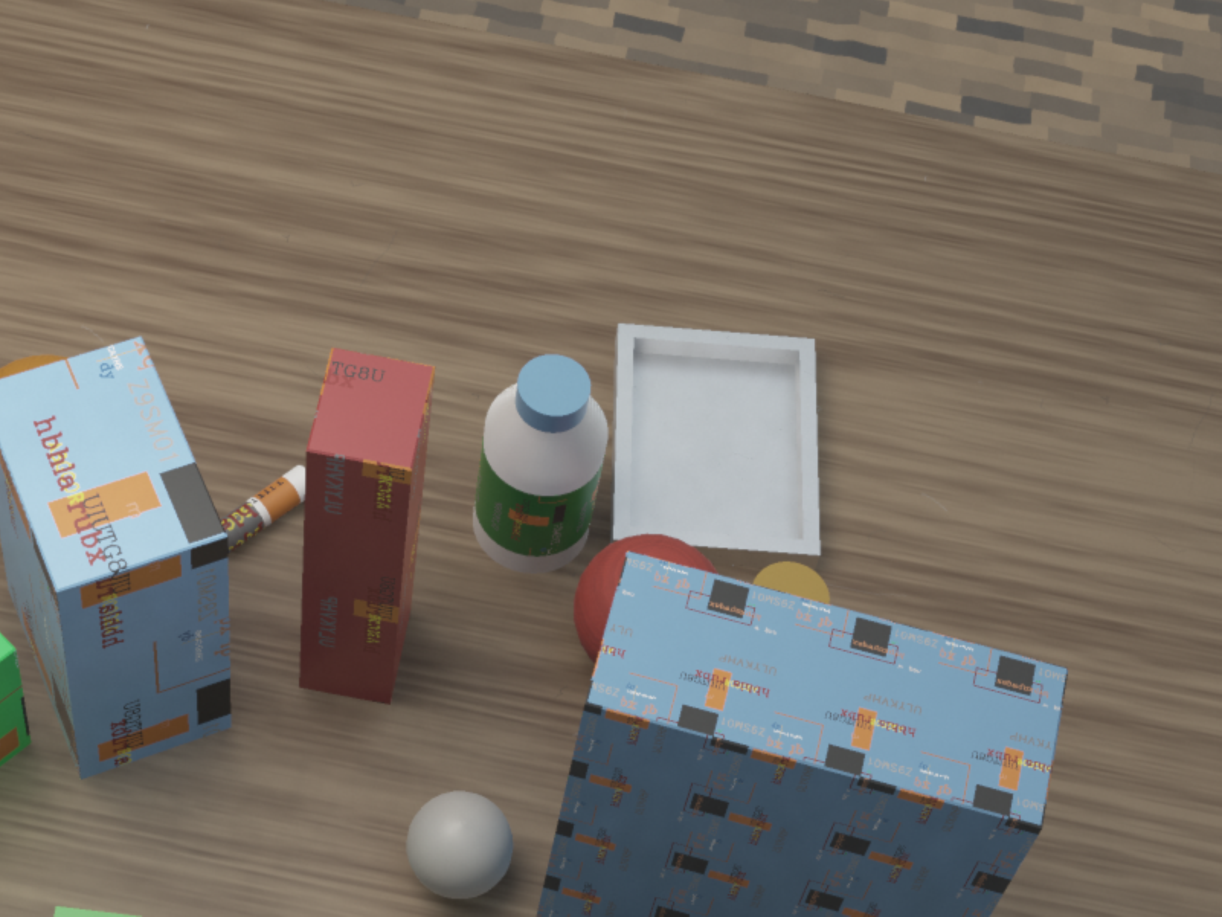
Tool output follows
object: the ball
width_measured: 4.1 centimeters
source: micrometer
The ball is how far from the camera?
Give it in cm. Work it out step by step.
Physical size ≈ 4.1 cm (as stated)
Opposite edges: (408, 845), (511, 845)
Size in the image = 511 - 408 = 103 px
Focal length ≈ 2690 px
Depth = focal length * physical size / size in the image = 2690 * 4.1 / 103 = 107.1 cm
